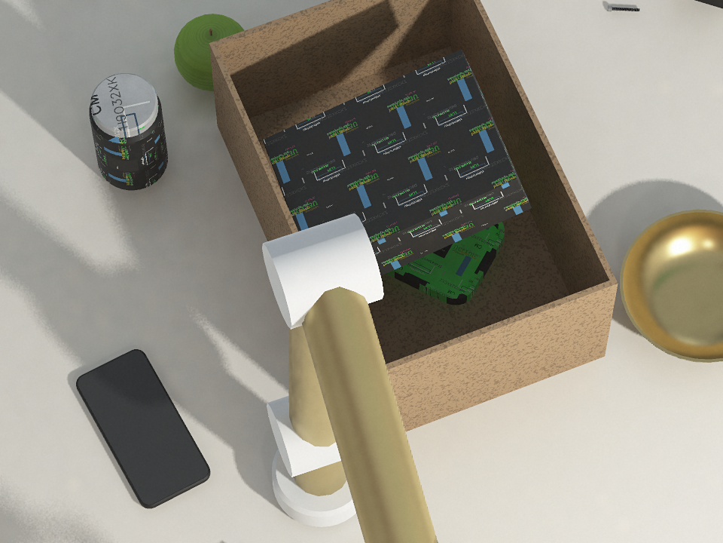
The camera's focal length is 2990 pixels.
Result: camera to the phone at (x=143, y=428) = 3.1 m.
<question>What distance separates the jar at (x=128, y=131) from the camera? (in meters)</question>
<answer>About 3.1 m.</answer>
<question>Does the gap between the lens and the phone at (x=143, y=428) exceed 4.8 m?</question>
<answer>No.</answer>
